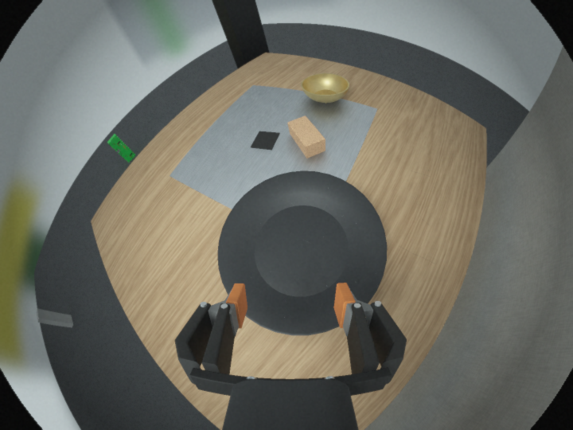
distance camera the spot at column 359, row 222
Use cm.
26.7 centimetres
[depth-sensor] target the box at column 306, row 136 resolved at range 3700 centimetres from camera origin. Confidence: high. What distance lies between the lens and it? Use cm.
That 3700 centimetres doesn't fit this picture. I'd estimate 32.2 centimetres.
